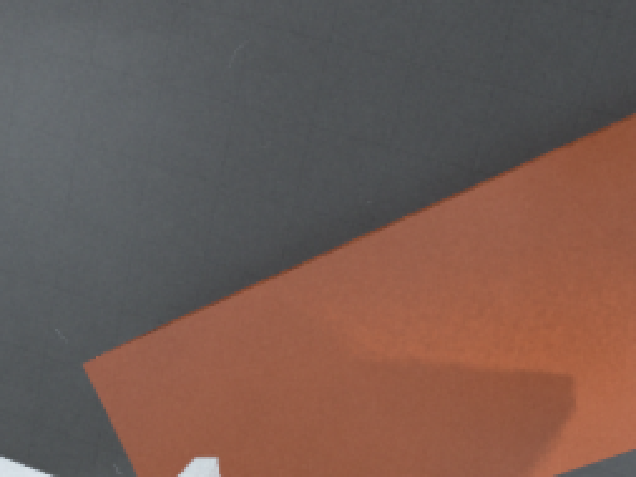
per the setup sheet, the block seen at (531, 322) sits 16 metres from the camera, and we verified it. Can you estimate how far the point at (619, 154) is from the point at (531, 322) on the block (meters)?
approx 0.03 metres
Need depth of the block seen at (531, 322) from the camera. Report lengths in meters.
That 16 metres doesn't fit this picture. I'd estimate 0.13 metres.
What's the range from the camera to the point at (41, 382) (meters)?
That's 0.21 metres.
